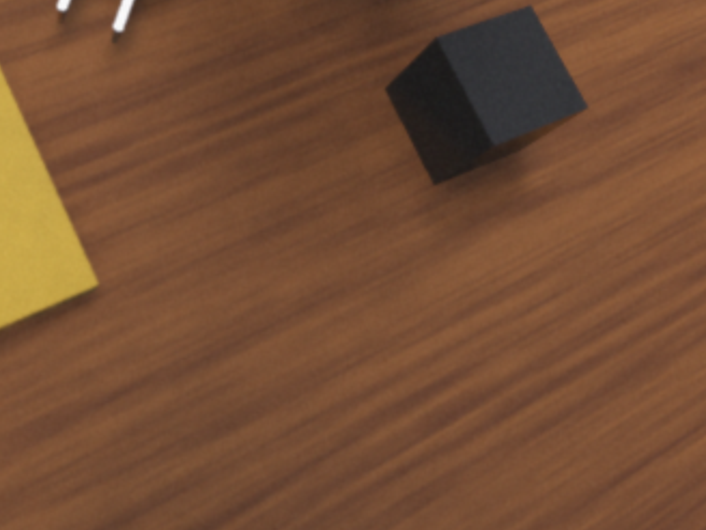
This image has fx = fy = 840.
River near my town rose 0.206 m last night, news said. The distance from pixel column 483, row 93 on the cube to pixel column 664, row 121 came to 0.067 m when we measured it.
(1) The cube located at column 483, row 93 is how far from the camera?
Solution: About 0.166 m.
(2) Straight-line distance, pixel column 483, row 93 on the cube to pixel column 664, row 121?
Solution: 0.067 m.
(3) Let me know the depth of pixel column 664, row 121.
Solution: About 0.214 m.
